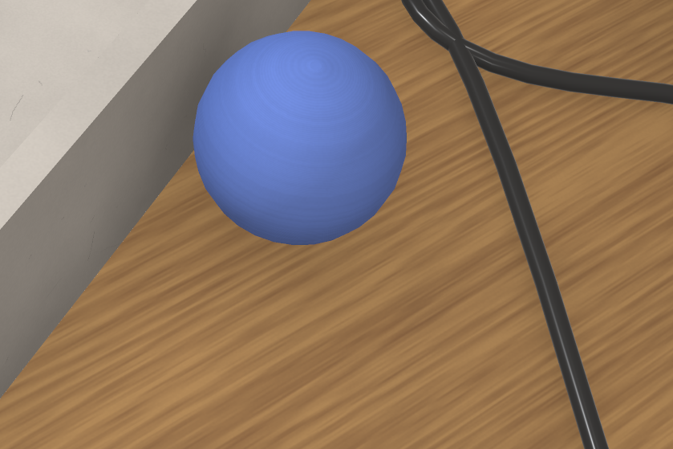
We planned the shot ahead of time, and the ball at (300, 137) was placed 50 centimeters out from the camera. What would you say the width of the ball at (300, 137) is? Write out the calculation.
Depth ≈ 50.0 cm (as stated)
Edge pixels: (192, 138), (406, 138)
Apparent size = 406 - 192 = 214 px
Focal length ≈ 1560 px
Physical size = depth * apparent size / focal length = 50.0 * 214 / 1560 = 6.9 cm
